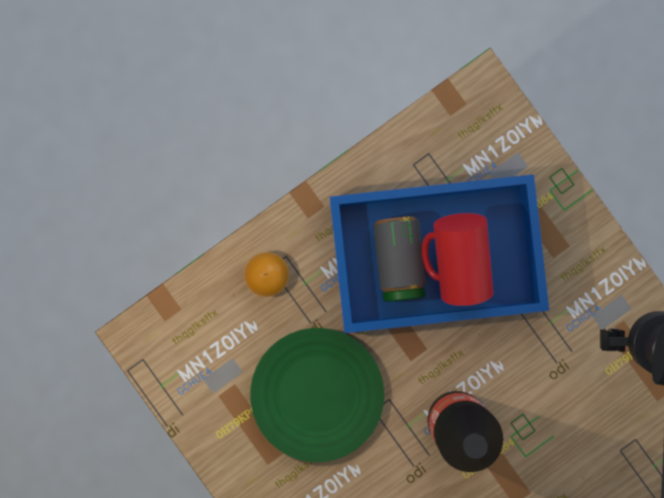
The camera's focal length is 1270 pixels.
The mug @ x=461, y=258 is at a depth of 1.78 m.
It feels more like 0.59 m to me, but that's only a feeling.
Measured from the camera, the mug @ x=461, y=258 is 1.78 m away.
